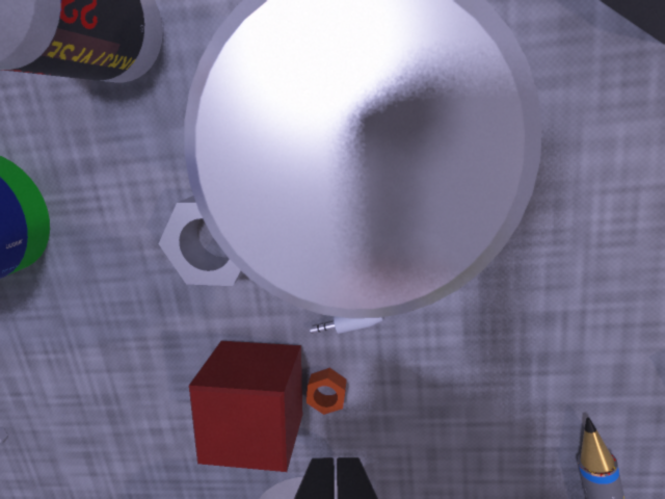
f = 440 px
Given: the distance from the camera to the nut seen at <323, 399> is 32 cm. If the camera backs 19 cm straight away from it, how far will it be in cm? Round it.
51
